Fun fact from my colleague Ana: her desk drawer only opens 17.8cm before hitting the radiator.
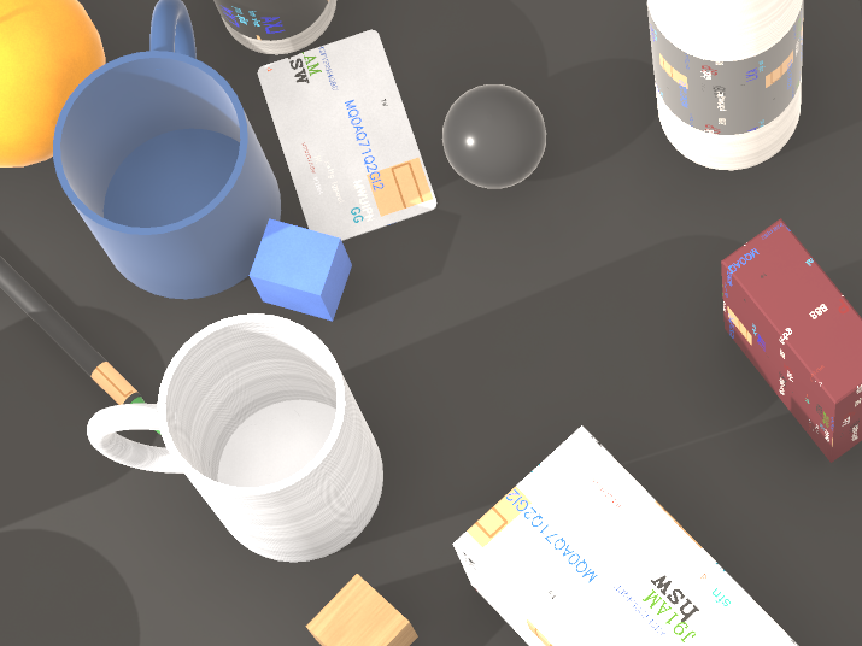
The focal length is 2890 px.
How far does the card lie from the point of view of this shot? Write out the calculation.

True span ≈ 5.3 cm
Endpoints: (286, 158), (406, 118)
Span in the image = √((406 − 286)² + (158 − 118)²) = 126 px
Distance = focal length × true span / span in the image = 2890 × 5.3 / 126 = 121.6 cm
